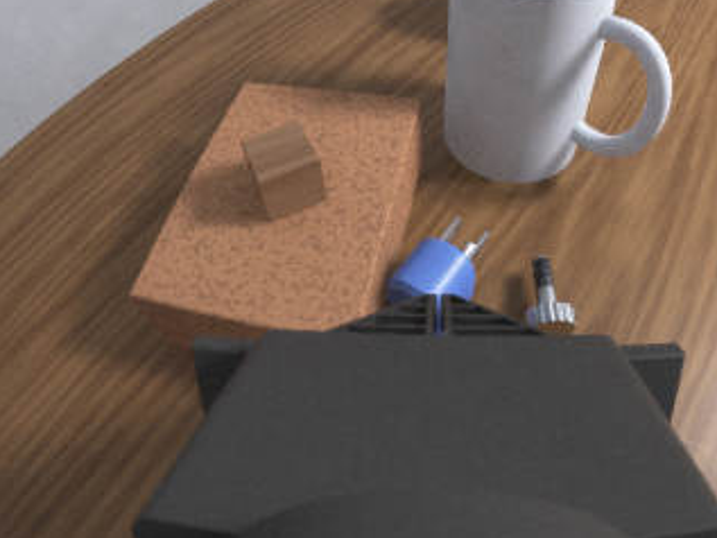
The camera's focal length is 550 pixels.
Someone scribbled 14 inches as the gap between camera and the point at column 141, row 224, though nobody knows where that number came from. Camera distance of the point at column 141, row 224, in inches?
Roughly 10.1 inches from the viewpoint.
